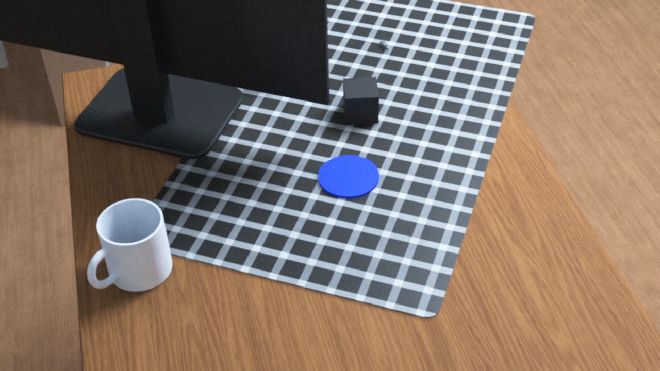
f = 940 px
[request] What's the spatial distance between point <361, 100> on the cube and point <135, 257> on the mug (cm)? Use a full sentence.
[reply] Point <361, 100> on the cube and point <135, 257> on the mug are 42.5 cm apart.
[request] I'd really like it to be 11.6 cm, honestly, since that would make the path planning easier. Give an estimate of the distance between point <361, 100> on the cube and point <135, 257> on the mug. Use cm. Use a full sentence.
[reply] A straight line from point <361, 100> on the cube to point <135, 257> on the mug would be 42.5 cm long.
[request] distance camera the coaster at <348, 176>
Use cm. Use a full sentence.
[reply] Seen from the camera, the coaster at <348, 176> lies at a depth of 131.5 cm.
